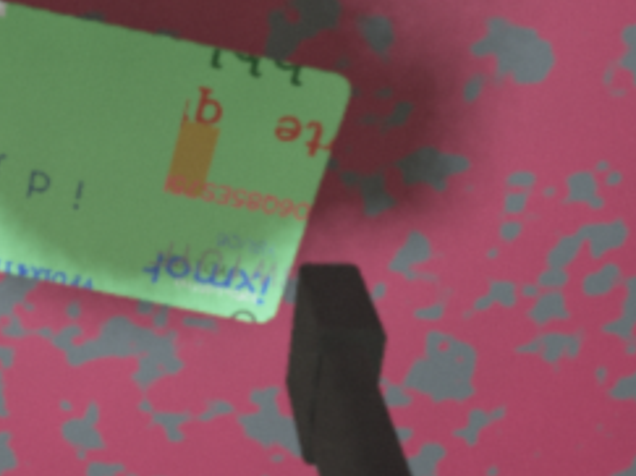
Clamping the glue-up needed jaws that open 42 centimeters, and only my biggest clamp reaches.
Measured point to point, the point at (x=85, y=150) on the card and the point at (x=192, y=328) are 4.5 centimeters apart.
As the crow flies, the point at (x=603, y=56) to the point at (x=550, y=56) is 0.9 centimeters.
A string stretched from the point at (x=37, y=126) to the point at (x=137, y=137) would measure 1.8 centimeters.
